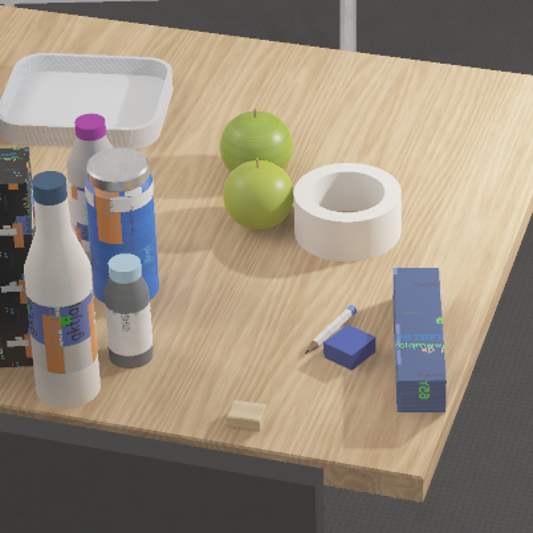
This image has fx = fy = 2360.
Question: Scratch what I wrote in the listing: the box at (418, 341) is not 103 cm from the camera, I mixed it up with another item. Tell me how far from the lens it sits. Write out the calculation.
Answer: Real size ≈ 4.6 cm
Opposite edges: (394, 341), (443, 339)
Size in the image = √((443 - 394)² + (341 - 339)²) = 49 px
Distance from the camera = focal length × real size / size in the image = 2360 × 4.6 / 49 = 221.6 cm
